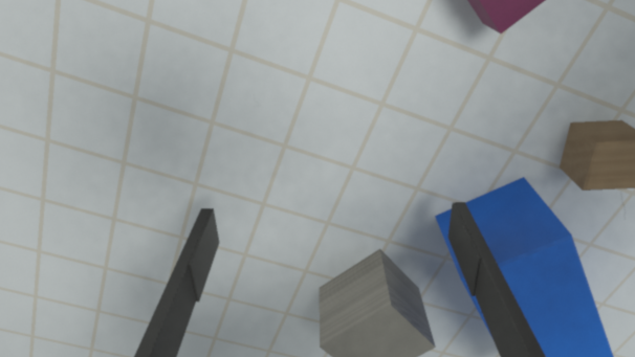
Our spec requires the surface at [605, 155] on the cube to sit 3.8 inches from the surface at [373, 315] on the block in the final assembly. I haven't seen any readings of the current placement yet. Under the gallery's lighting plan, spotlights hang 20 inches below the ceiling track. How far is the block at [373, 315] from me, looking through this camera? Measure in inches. I'd say 7.4 inches.
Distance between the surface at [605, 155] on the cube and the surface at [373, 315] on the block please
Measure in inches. approx 4.4 inches
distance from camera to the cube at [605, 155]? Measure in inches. 6.7 inches.
